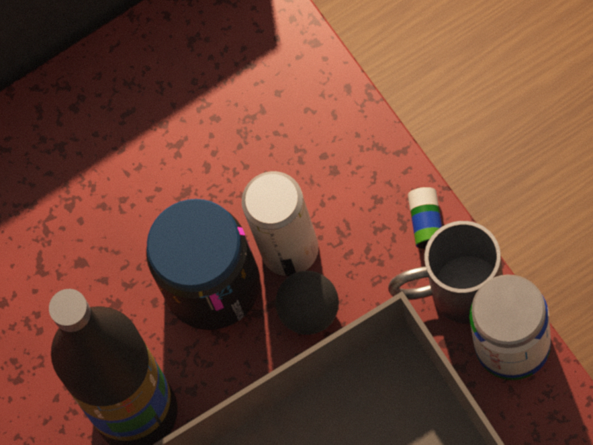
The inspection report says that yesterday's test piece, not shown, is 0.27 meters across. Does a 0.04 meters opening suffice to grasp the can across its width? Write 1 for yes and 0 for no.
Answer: 0
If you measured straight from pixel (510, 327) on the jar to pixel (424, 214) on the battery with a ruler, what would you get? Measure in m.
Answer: about 0.17 meters
